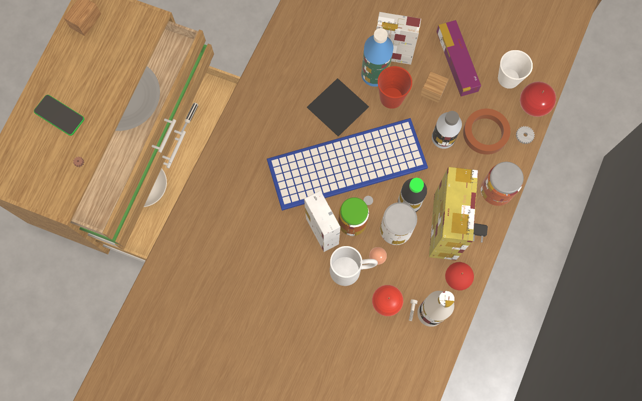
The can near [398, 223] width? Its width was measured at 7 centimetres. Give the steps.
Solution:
Physical size ~ 7.0 cm (from the question)
No estimate is needed, so the answer is 7.0 cm.
